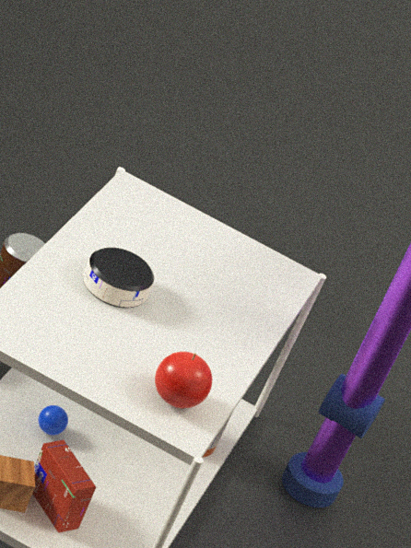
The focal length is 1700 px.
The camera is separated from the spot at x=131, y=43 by 3.25 meters.
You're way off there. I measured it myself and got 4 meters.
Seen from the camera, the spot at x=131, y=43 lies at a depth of 4 meters.
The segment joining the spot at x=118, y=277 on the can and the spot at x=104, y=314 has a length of 0.06 meters.
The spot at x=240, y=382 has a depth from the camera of 2.54 meters.
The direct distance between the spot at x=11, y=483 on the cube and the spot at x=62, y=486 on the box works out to 0.08 meters.
